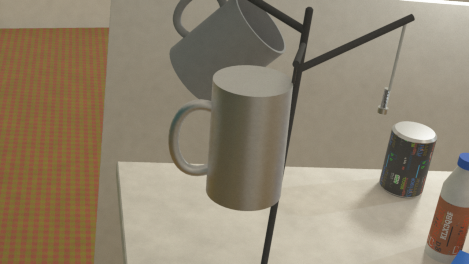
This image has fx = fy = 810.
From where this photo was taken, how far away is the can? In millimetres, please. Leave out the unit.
1311
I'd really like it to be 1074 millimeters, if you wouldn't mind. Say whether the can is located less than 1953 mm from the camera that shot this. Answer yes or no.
Yes
